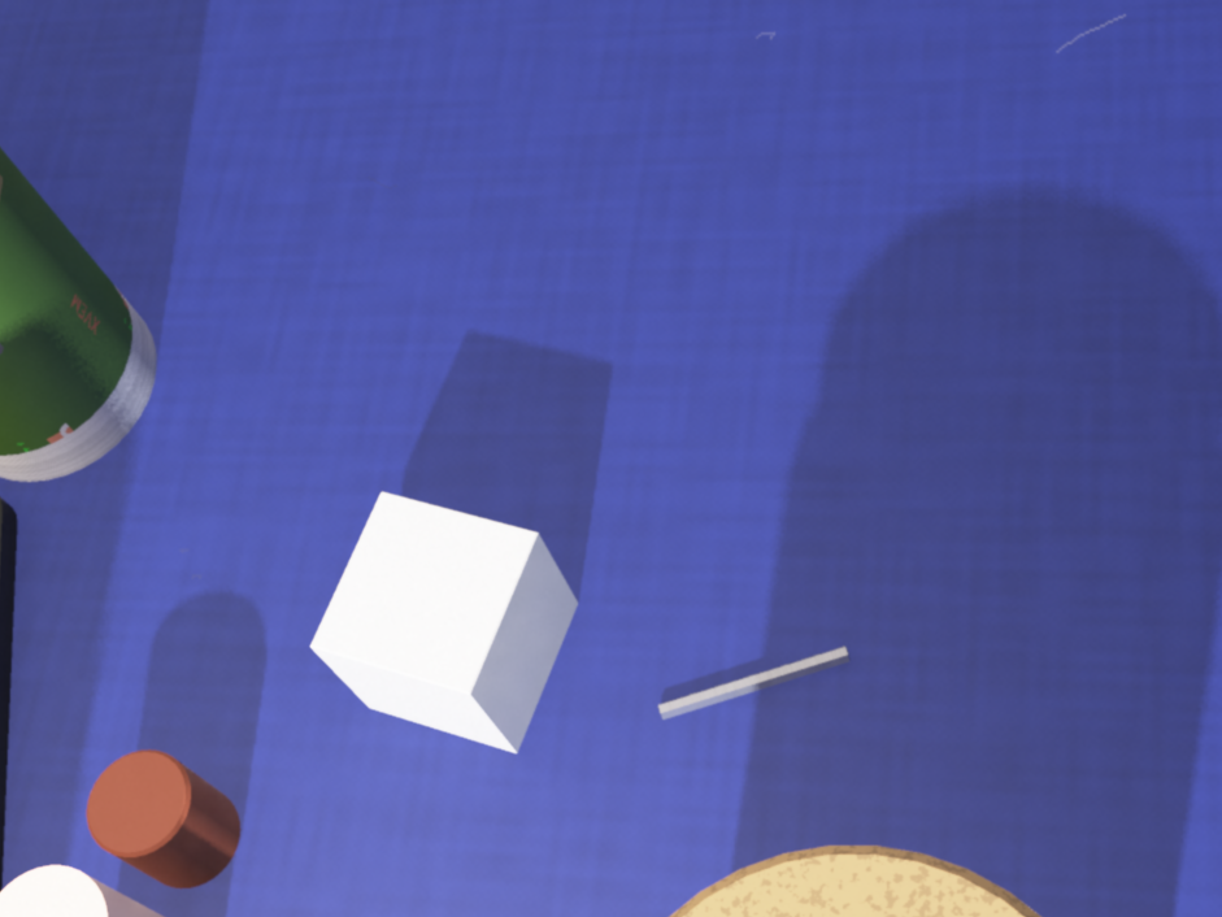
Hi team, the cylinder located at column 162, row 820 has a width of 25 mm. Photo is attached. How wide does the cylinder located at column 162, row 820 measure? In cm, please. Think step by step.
Physical size = 2.5 cm (your figure)
No estimate is needed, so the answer is 2.5 cm.
